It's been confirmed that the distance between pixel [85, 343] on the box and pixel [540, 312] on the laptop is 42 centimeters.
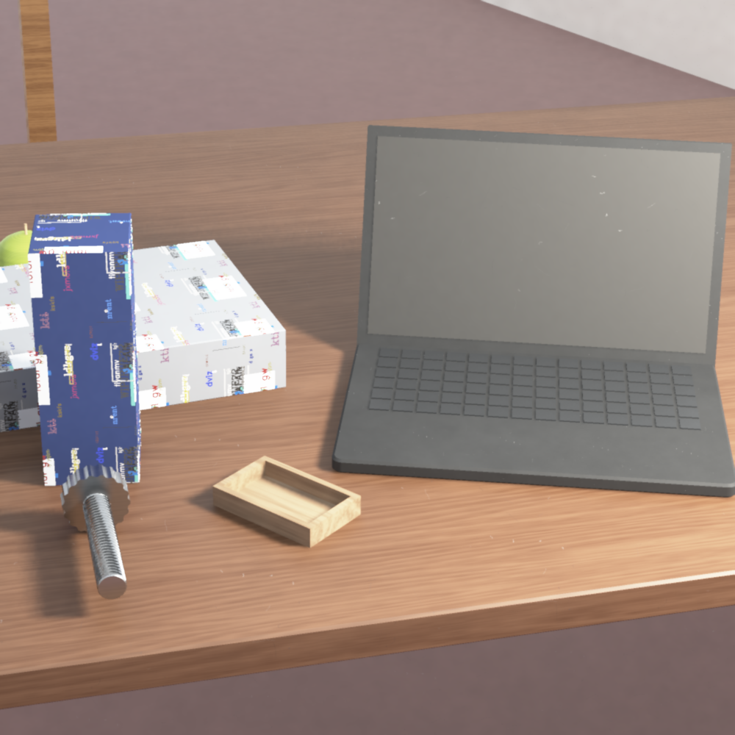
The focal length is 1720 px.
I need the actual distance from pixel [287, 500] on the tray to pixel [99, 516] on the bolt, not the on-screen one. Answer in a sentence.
The straight-line distance between pixel [287, 500] on the tray and pixel [99, 516] on the bolt is 14.9 centimeters.
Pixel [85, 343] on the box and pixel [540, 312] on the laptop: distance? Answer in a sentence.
Measured in 3D, the distance from pixel [85, 343] on the box to pixel [540, 312] on the laptop is 42 centimeters.
